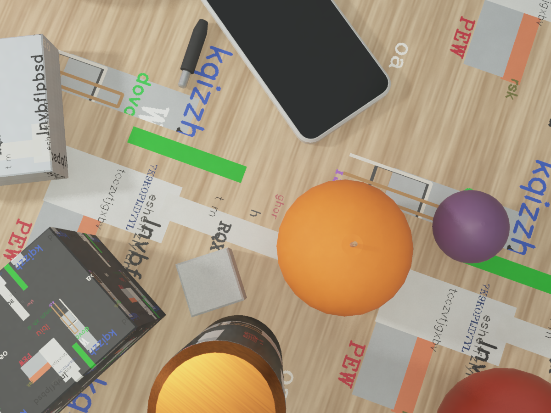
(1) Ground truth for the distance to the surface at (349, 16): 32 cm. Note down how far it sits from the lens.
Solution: 32 cm
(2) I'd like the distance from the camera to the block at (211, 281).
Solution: 27.8 cm
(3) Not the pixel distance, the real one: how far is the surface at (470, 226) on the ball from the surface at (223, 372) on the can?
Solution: 14.4 cm
